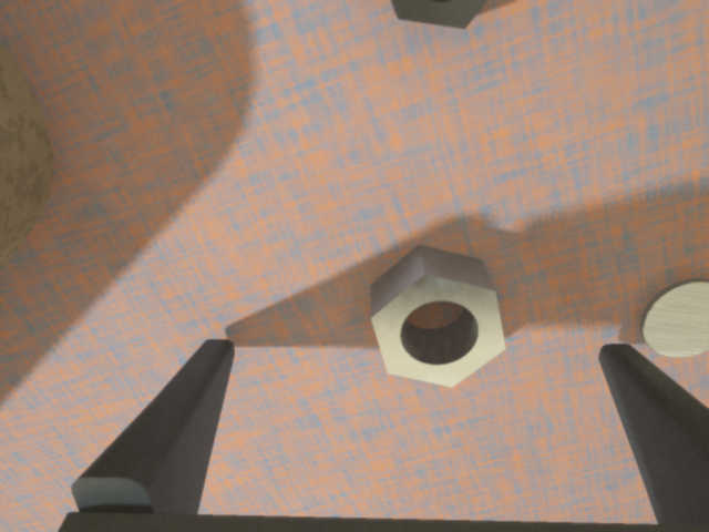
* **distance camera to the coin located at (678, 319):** 5.1 in
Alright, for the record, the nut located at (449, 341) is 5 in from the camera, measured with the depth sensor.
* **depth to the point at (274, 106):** 4.3 in
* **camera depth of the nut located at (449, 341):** 5 in
